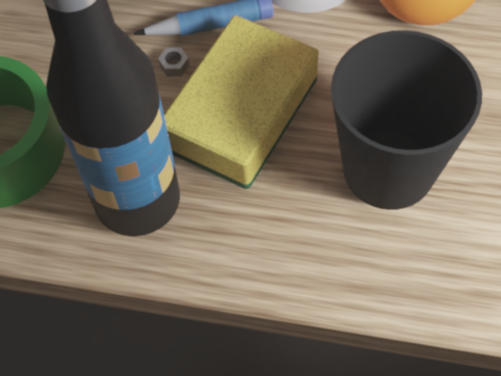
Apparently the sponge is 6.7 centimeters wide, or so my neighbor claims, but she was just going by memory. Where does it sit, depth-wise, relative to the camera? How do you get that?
True size: about 7.5 cm
Opposite edges: (195, 71), (286, 127)
Apparent size = sqrt((286 - 195)^2 + (127 - 71)^2) = 107 px
Focal length: about 870 px
Distance = focal length * true size / apparent size = 870 * 7.5 / 107 = 61.0 cm
